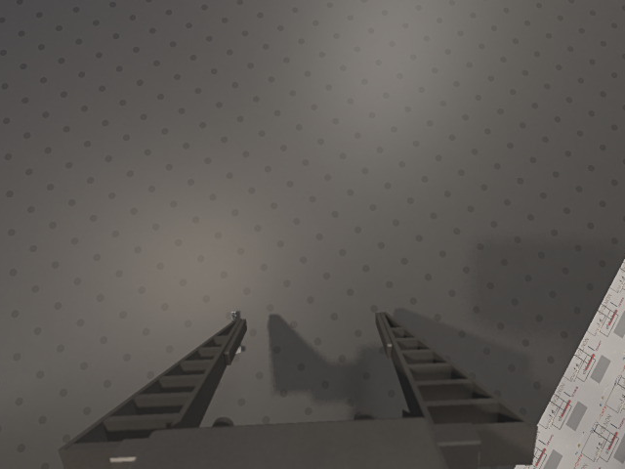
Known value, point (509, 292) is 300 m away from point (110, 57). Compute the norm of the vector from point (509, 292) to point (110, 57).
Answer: 300 m can't be right. It looks like about 304 mm.
